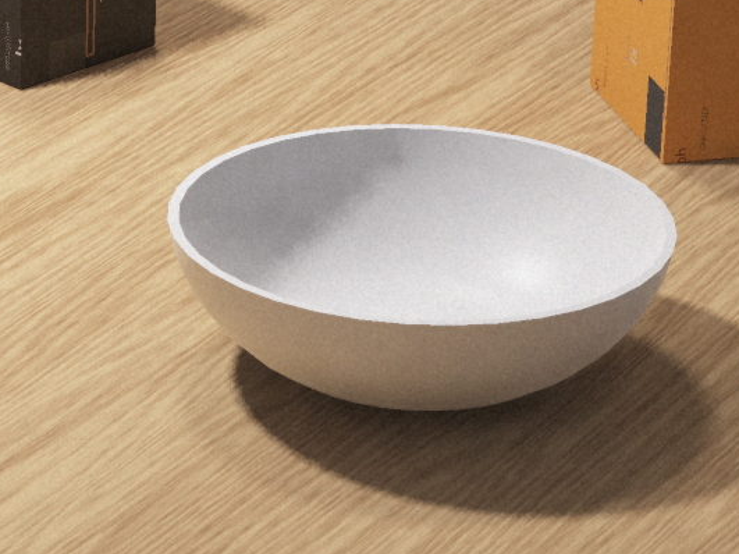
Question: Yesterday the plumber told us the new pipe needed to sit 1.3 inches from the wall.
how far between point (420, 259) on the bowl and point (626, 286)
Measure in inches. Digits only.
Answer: 4.2

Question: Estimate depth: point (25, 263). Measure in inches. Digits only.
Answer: 50.4

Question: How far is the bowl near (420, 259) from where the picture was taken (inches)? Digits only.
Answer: 49.8

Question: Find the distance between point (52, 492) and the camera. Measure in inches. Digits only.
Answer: 45.1

